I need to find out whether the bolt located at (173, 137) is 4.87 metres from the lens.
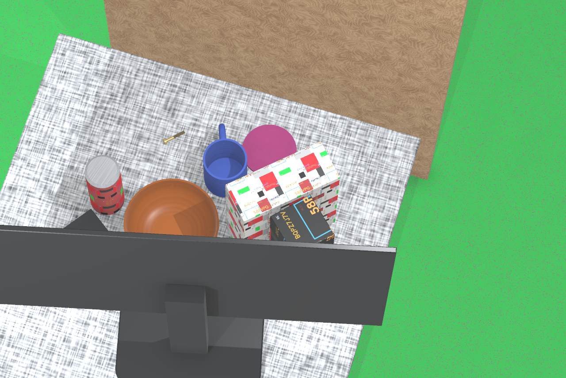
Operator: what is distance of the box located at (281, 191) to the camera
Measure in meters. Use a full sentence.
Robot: The distance from the camera to the box located at (281, 191) is 3.25 metres.
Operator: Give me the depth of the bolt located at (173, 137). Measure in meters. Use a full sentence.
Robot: The bolt located at (173, 137) has a depth from the camera of 3.49 metres.
